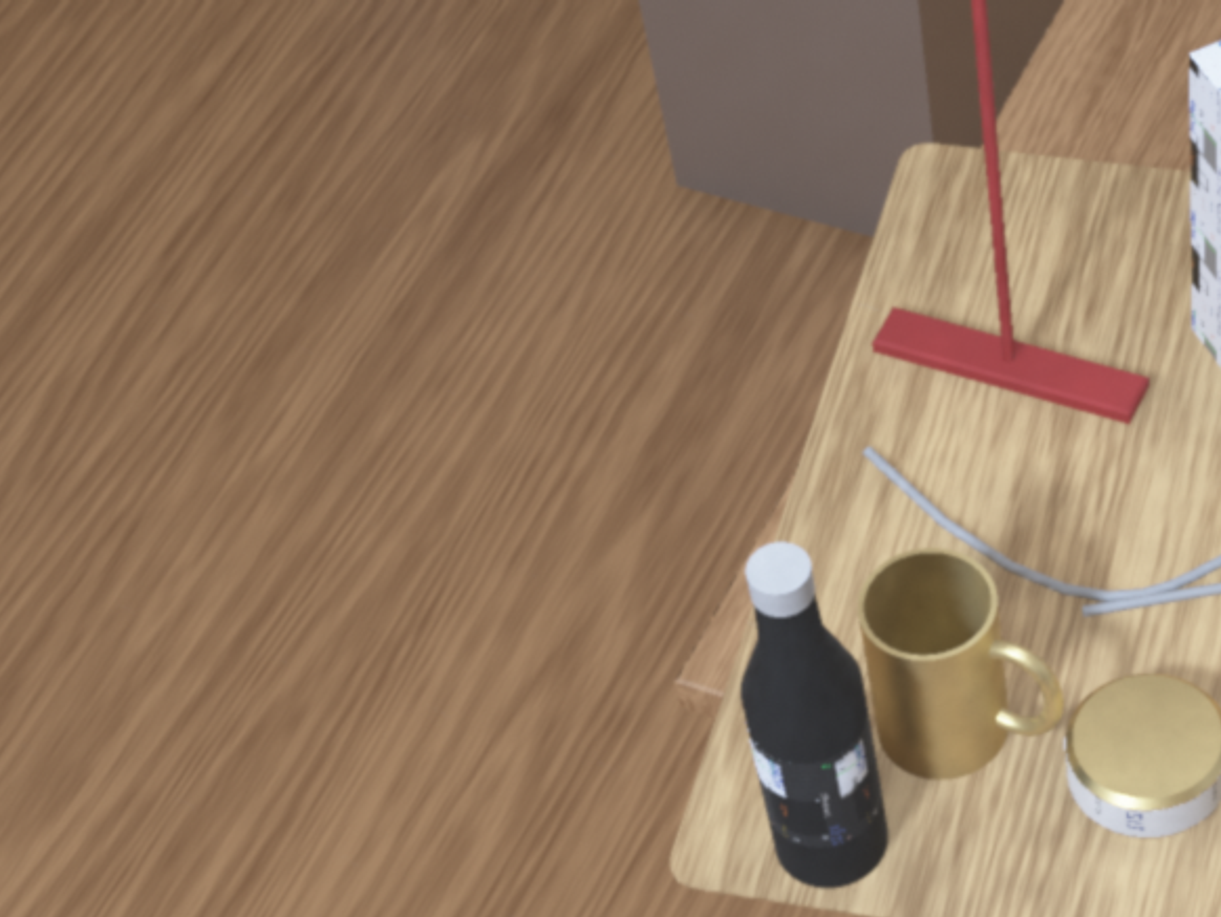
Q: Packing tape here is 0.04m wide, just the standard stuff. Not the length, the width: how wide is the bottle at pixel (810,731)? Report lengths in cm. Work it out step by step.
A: Distance ≈ 145.8 cm
Edges: (748, 726), (867, 704)
Size in the image = √((867 - 748)² + (726 - 704)²) = 121 px
Focal length ≈ 3040 px
Actual size = distance × size in the image / focal length = 145.8 × 121 / 3040 = 5.8 cm
